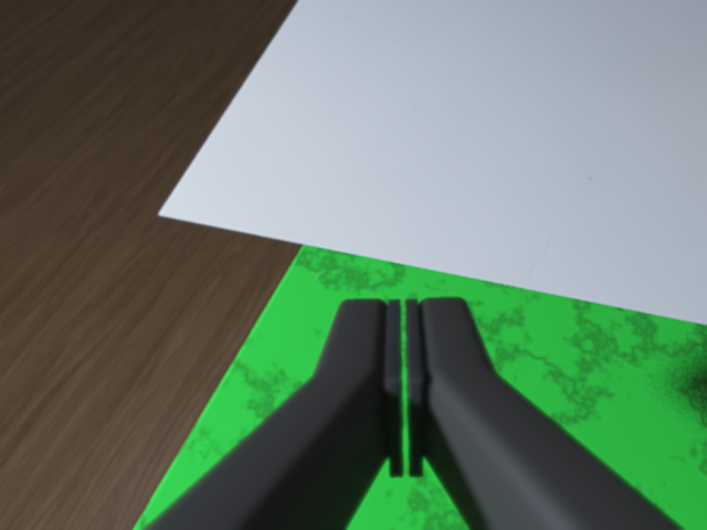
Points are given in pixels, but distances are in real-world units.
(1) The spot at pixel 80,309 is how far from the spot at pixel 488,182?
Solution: I get 951mm.
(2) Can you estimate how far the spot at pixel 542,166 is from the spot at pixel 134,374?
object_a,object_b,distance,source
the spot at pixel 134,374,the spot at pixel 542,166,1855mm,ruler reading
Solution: It's 1855mm, as stated.
